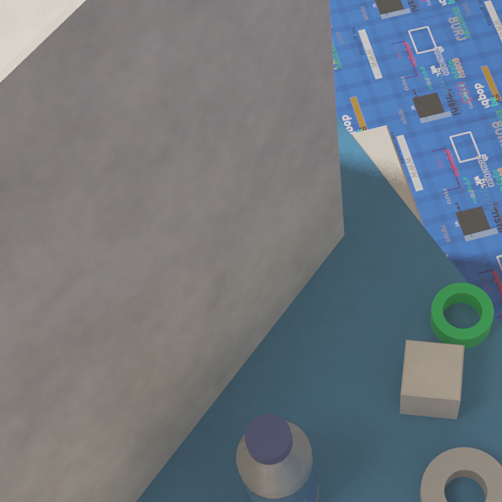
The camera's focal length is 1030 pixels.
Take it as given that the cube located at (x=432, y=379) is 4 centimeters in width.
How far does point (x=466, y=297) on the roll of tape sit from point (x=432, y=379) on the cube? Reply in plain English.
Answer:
It comes to 9 centimeters.
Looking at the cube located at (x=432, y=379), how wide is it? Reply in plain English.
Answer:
Using the given value, 4 centimeters.
